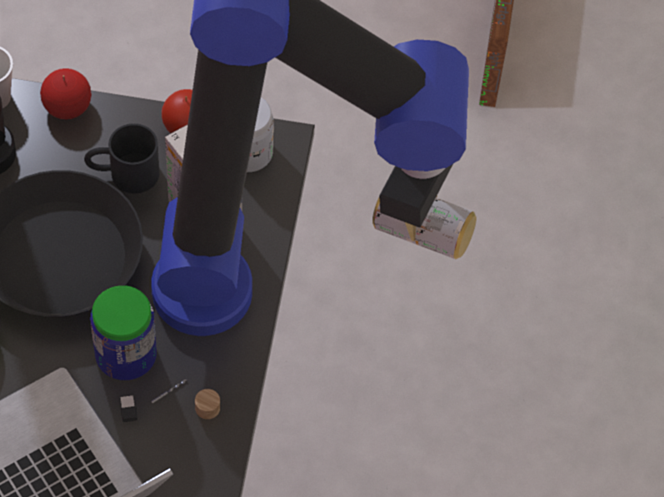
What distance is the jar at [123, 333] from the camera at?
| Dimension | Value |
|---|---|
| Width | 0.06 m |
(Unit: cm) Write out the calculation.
Physical size = 6.0 cm (from the question)
Opposite edges: (92, 335), (154, 330)
Size in the image = sqrt((154 - 92)^2 + (335 - 330)^2) = 62 px
Focal length: about 2020 px
Depth = focal length * physical size / size in the image = 2020 * 6.0 / 62 = 195.5 cm
